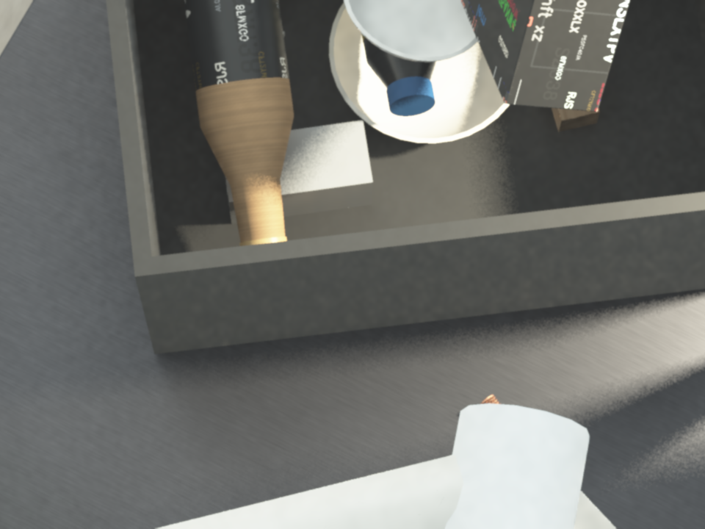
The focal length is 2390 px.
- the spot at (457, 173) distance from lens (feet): 5.2
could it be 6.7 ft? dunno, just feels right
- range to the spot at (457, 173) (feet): 5.2
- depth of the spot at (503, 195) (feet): 5.2
